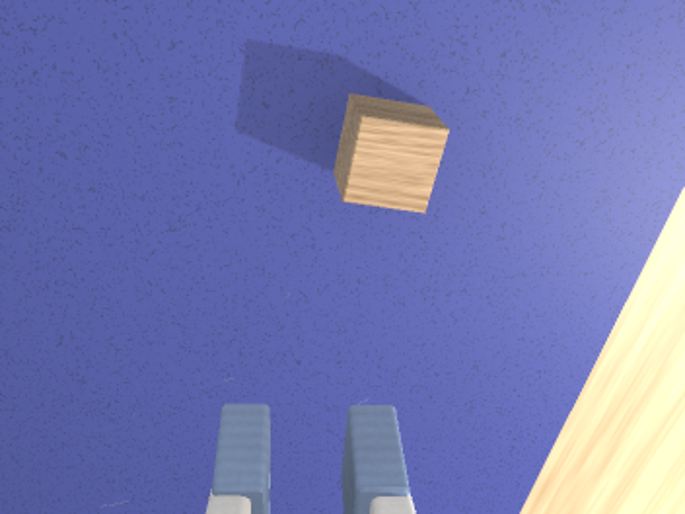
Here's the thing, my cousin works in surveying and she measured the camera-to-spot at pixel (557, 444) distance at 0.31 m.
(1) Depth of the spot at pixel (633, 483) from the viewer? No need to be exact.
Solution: 0.33 m
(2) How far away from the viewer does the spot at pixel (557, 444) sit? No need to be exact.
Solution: 0.31 m
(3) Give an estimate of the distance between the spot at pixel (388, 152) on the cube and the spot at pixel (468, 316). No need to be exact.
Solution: 0.1 m
